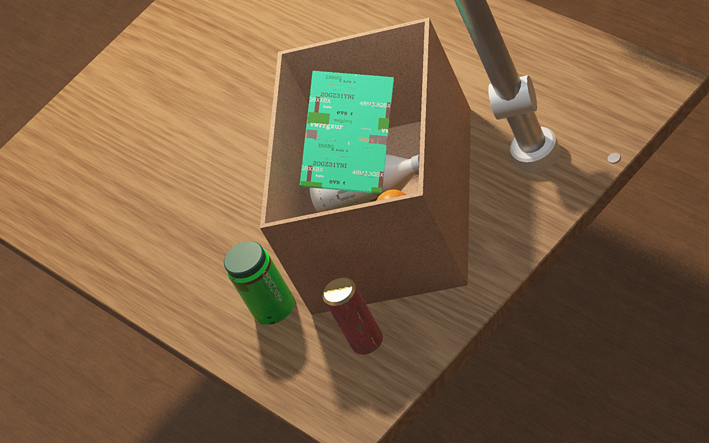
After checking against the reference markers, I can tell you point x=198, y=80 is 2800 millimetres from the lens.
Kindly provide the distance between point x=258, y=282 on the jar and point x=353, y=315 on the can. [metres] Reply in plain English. Straight line: 0.14 meters.
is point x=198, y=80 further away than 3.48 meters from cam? no
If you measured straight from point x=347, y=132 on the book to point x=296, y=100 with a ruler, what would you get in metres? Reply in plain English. I get 0.13 meters.
